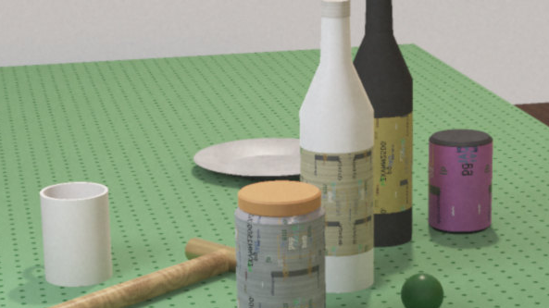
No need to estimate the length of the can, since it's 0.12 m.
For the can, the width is 0.07 m.
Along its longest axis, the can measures 0.12 m.
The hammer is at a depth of 1.59 m.
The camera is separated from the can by 1.79 m.
